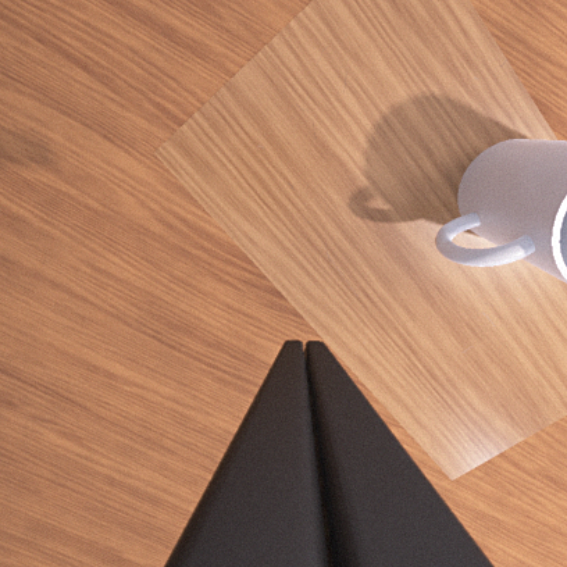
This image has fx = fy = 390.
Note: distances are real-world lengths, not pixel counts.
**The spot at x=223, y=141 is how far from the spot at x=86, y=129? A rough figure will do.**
4 inches.

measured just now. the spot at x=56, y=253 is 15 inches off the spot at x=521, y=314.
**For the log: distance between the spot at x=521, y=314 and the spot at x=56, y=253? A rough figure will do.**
15 inches.

